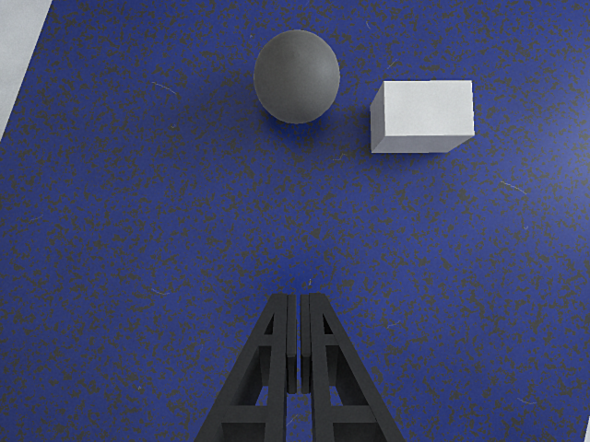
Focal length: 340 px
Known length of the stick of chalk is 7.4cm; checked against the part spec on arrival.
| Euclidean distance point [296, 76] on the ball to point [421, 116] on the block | 7.9cm |
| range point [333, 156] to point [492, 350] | 17.3cm |
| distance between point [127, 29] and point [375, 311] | 27.1cm |
